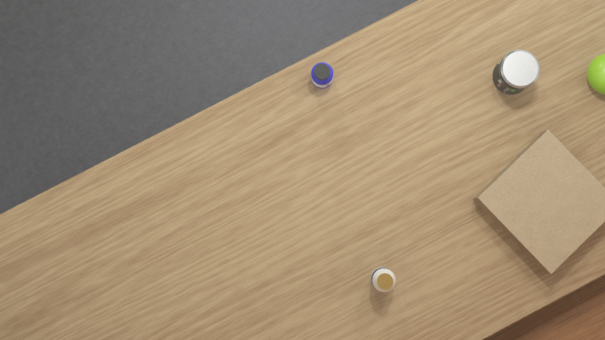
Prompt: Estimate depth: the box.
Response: 2.04 m

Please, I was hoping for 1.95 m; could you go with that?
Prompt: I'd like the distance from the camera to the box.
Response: 2.04 m

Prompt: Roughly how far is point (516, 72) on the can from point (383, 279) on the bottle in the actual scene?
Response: 0.46 m

